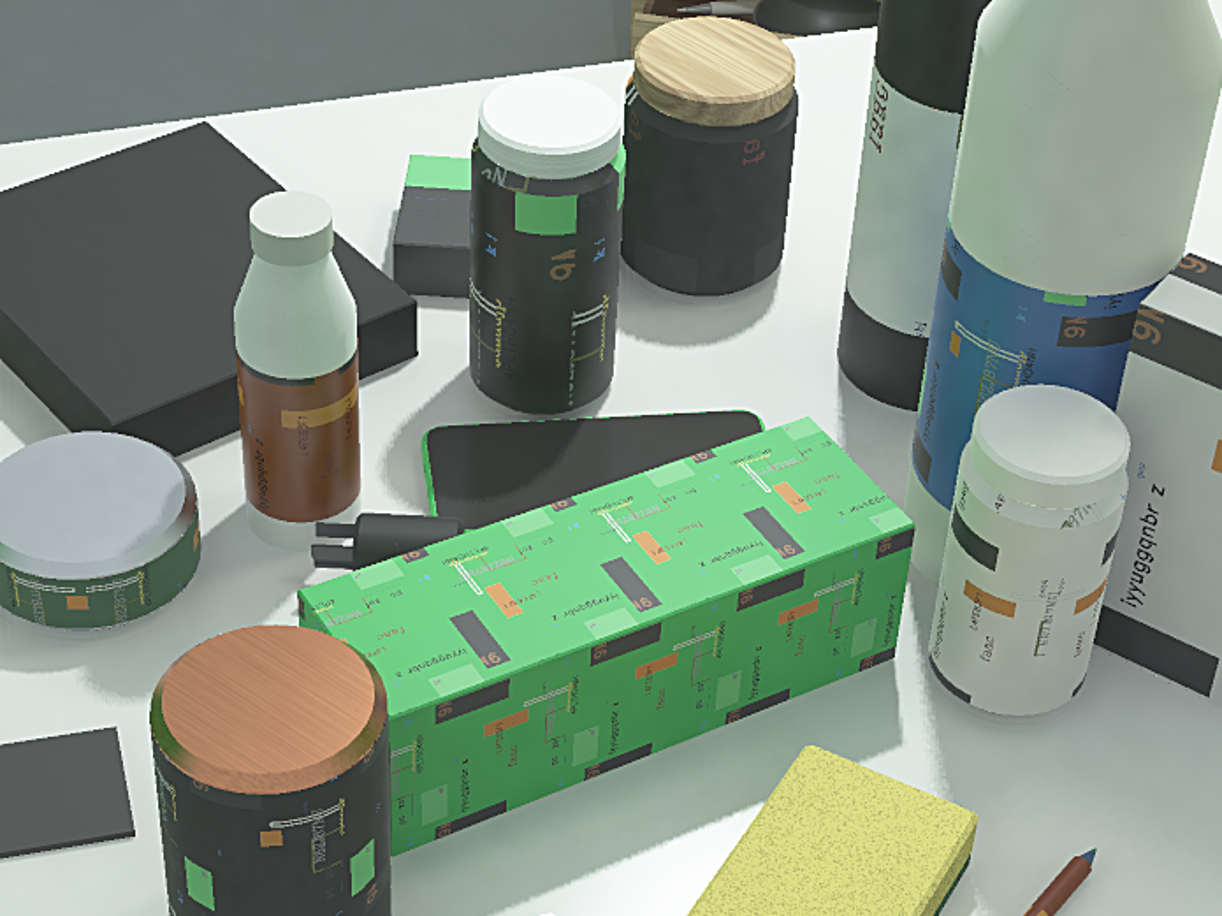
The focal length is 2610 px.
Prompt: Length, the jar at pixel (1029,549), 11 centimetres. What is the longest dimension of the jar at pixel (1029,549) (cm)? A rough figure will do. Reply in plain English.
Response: The stated value is 11 centimetres.

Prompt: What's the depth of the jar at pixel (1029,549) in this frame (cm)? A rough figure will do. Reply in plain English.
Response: The camera is 82 centimetres from the jar at pixel (1029,549).

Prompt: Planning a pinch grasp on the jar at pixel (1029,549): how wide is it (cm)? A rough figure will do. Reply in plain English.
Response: 5 centimetres

